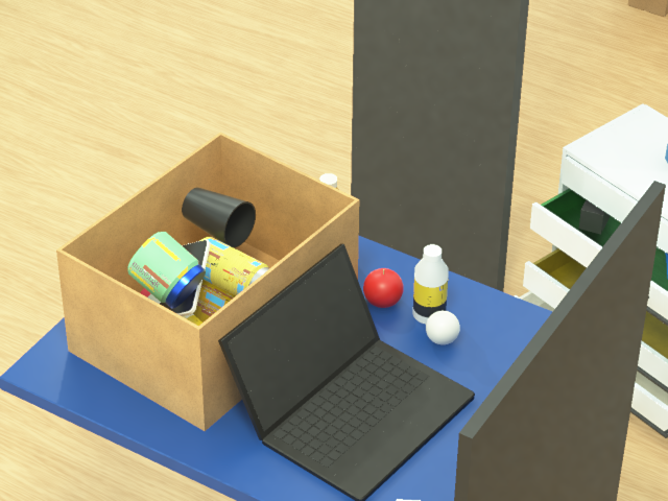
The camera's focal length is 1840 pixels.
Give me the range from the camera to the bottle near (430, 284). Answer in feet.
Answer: About 10 ft.
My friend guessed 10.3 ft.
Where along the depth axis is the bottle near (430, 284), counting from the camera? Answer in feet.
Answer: About 10 ft.
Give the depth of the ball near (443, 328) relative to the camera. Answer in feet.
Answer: About 10 ft.
